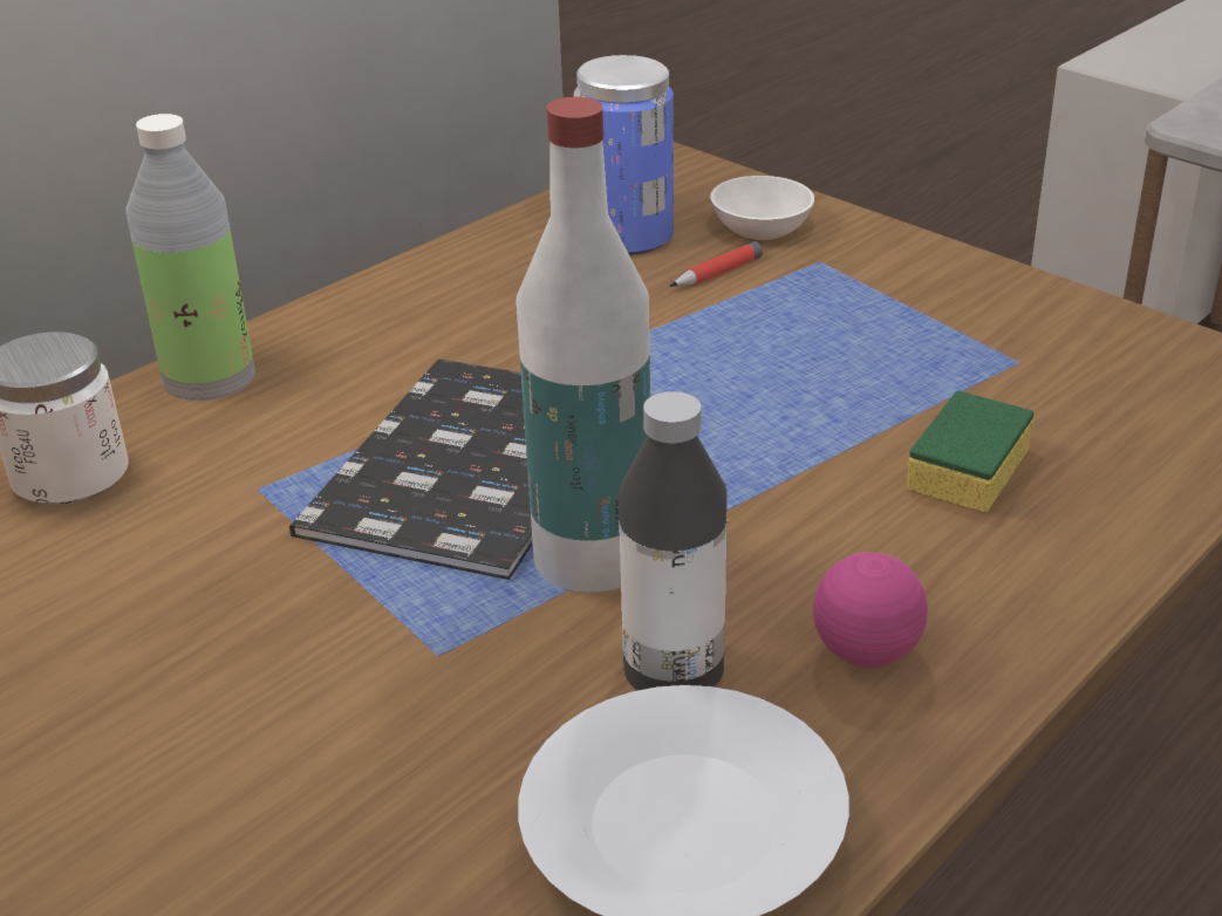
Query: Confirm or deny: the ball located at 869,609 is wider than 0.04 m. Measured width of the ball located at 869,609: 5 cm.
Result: yes
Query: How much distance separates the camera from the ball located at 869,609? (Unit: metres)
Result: Measured from the camera, the ball located at 869,609 is 0.687 m away.
